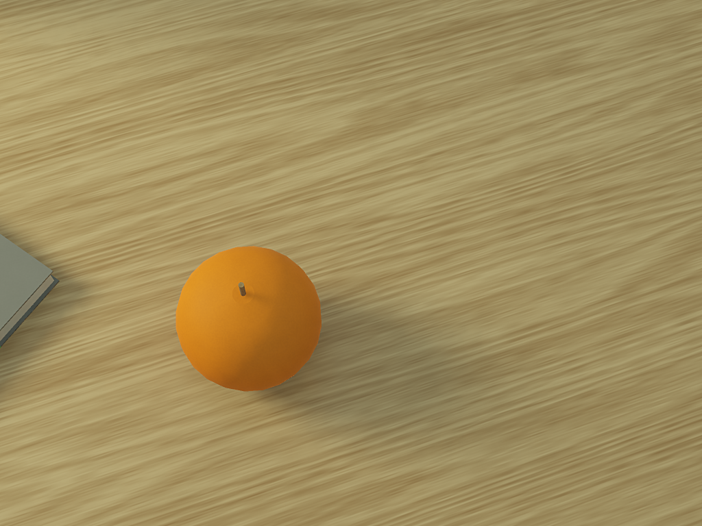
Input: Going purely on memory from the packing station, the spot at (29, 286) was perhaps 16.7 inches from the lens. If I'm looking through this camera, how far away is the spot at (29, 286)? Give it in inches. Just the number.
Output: 19.9
